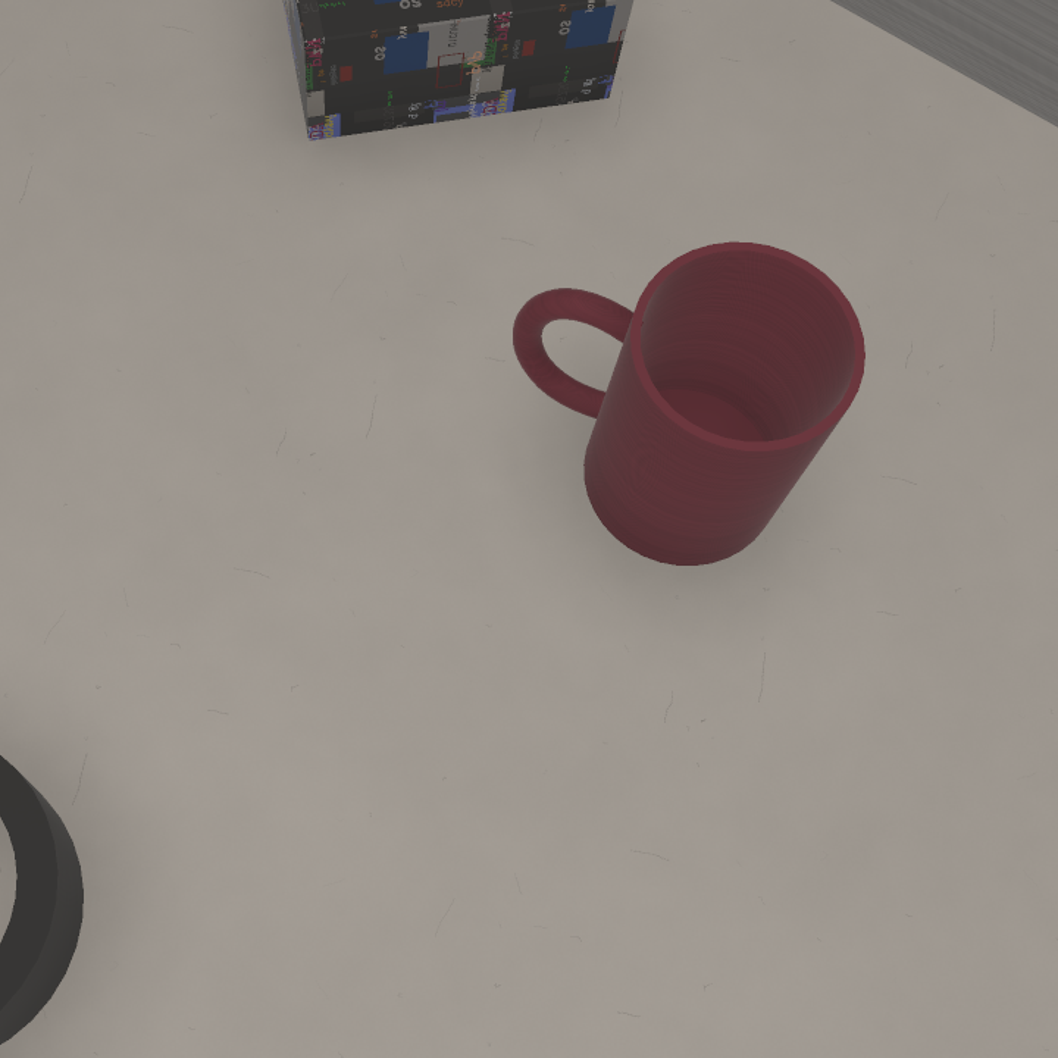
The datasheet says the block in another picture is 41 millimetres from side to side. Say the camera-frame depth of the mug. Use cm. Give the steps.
Actual size ≈ 10.1 cm
Edges: (586, 449), (854, 314)
Size in pixels = √((854 − 586)² + (449 − 314)²) = 300 px
Focal length ≈ 1560 px
Depth = focal length × actual size / size in pixels = 1560 × 10.1 / 300 = 52.5 cm
